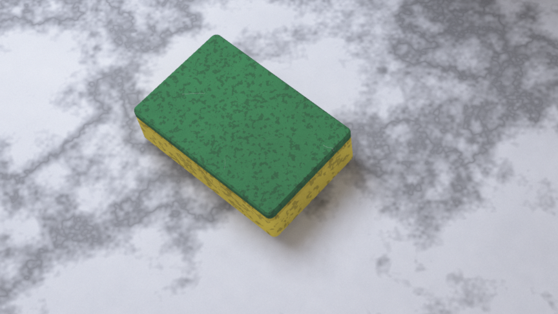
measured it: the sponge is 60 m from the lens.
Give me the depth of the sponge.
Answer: I think there's been a mix-up: it looks like 60 cm, not 60 m.
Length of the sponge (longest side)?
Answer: Approximately 10 cm.
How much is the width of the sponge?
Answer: roughly 7 cm
